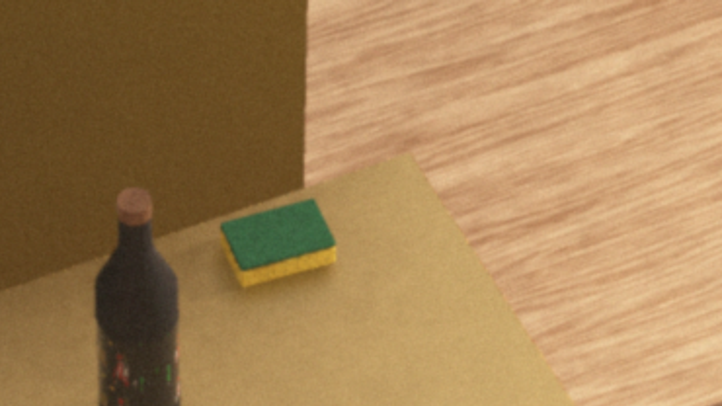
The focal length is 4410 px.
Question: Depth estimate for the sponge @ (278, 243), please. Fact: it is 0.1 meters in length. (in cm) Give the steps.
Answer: True span = 10.0 cm, as given
Opposite edges: (226, 256), (328, 228)
Span in pixels = sqrt((328 - 226)**2 + (256 - 228)**2) = 106 px
Distance from the camera = focal length * true span / span in pixels = 4410 * 10.0 / 106 = 416.0 cm
